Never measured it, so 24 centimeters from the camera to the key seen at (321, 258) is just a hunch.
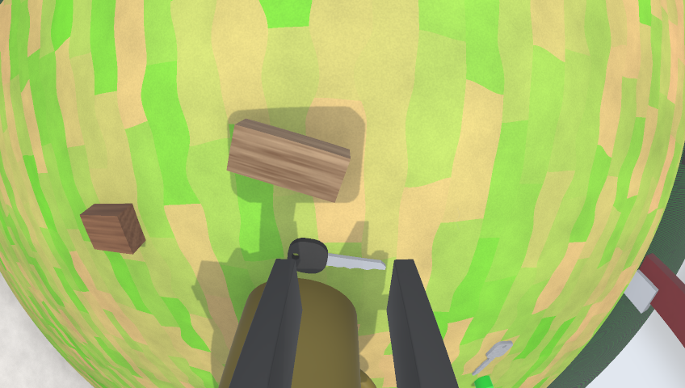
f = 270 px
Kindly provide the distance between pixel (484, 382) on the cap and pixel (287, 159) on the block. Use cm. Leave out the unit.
27.4

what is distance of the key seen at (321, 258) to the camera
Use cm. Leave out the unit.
12.9

